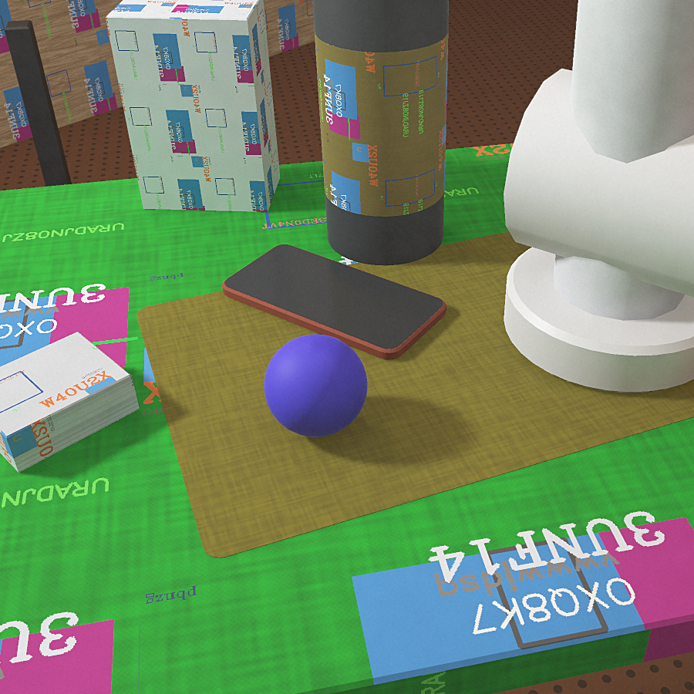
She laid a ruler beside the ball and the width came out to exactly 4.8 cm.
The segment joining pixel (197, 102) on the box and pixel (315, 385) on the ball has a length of 26.3 cm.
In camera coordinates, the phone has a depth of 53.9 cm.
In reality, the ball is 4.8 cm wide.
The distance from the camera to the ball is 42.2 cm.
